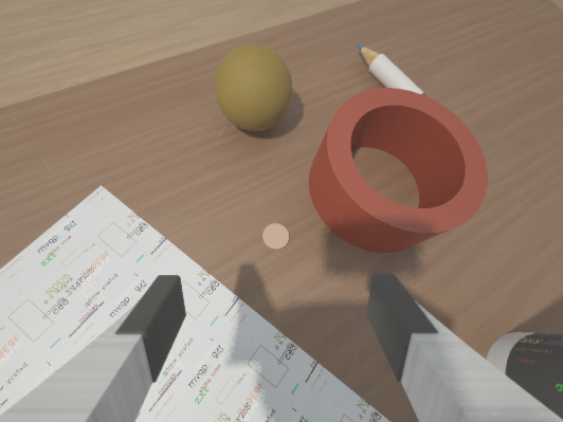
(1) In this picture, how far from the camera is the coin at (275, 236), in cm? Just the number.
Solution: 19
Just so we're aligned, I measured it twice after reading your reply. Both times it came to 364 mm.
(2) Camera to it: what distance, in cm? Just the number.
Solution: 36.4
